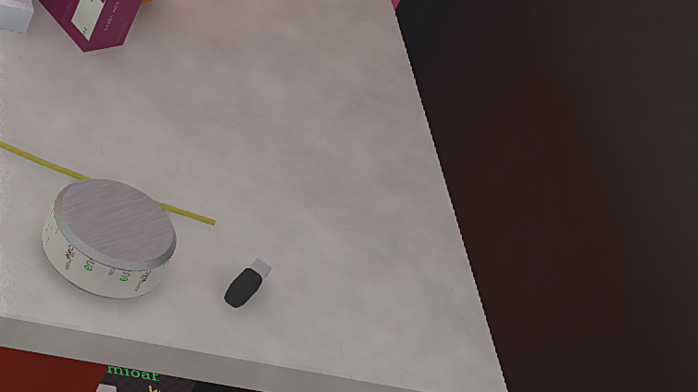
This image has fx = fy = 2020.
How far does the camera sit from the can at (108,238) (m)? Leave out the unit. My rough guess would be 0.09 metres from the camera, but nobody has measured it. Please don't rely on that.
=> 1.3
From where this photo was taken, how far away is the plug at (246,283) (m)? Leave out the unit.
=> 1.35
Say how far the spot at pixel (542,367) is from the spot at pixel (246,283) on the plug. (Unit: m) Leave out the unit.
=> 0.37
